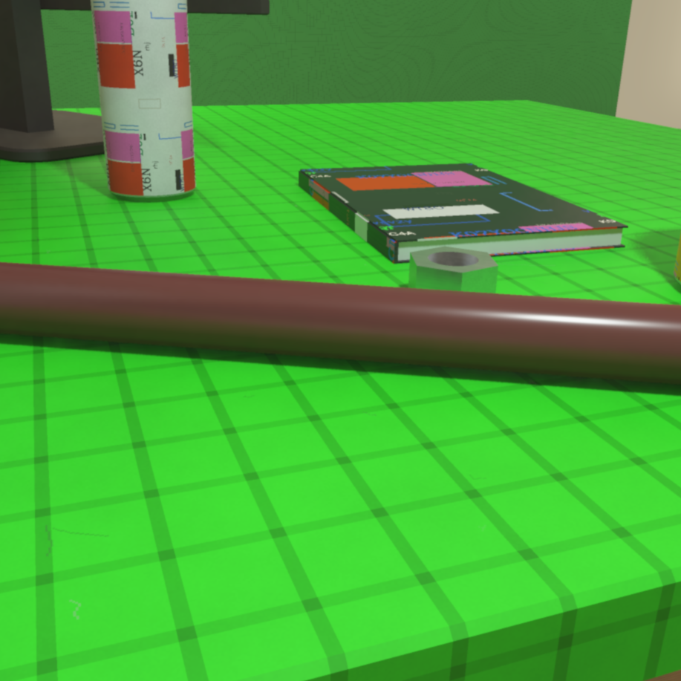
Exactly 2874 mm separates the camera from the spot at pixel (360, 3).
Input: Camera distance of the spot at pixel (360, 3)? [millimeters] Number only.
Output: 2874
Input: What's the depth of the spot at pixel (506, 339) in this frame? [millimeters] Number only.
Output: 189
